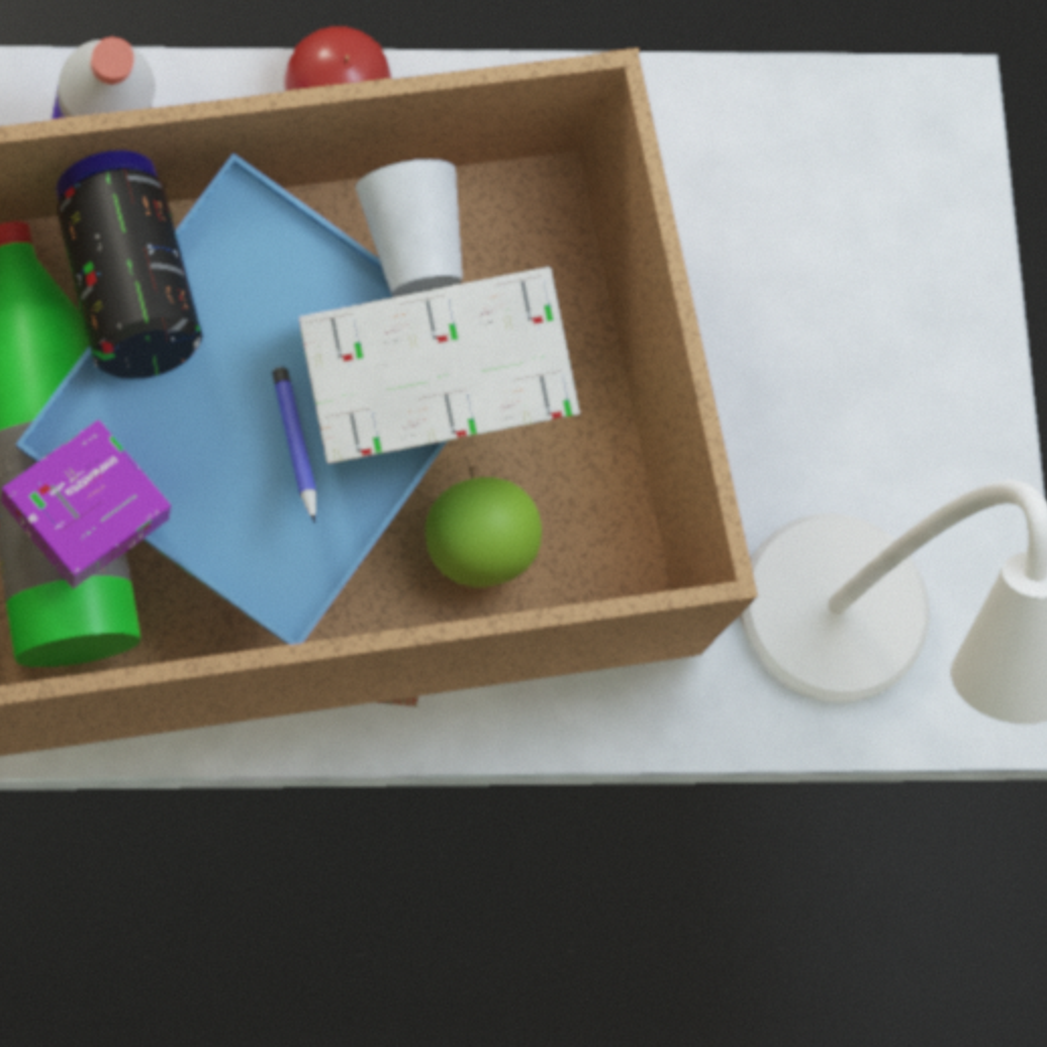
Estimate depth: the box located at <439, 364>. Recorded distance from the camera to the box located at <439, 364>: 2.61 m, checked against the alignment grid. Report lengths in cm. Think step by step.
Distance = 261.0 cm (from the question)
Answer: 261.0 cm
